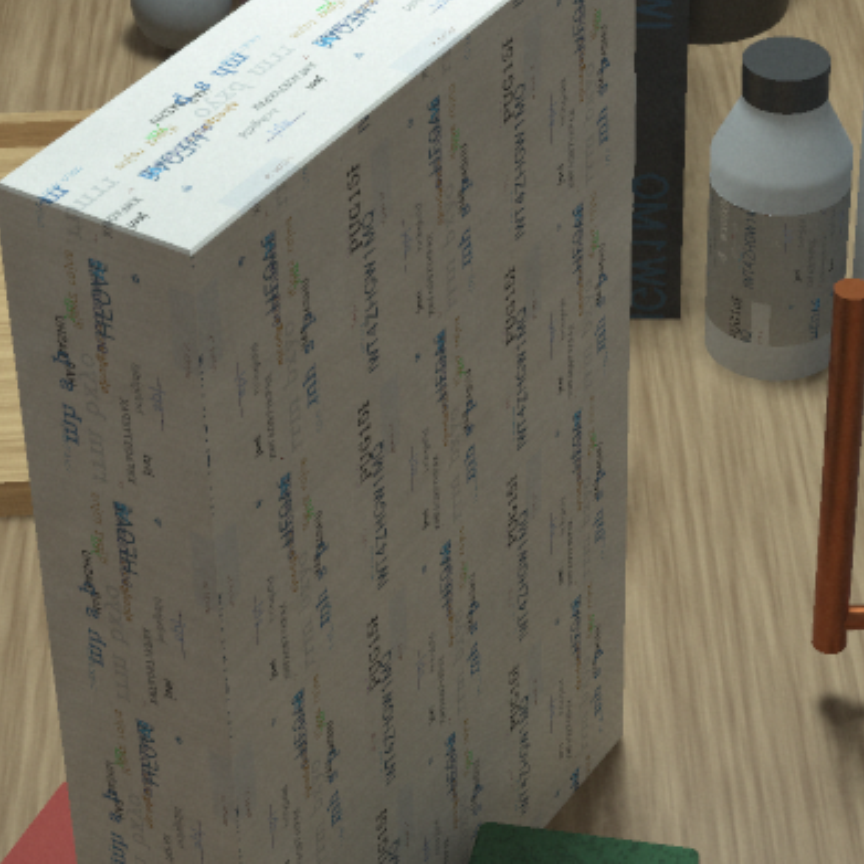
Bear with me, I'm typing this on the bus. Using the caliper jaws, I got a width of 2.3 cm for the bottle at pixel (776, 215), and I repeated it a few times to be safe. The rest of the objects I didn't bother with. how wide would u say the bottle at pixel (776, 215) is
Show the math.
Actual size ≈ 2.3 cm (from the question)
There's nothing to calculate: the width is 2.3 cm.
